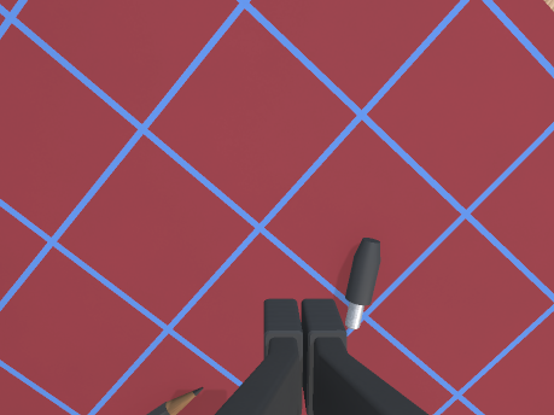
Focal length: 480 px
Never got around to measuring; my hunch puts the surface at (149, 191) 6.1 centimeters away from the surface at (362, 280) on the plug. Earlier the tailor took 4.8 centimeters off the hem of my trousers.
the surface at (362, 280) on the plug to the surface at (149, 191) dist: 8.1 centimeters.
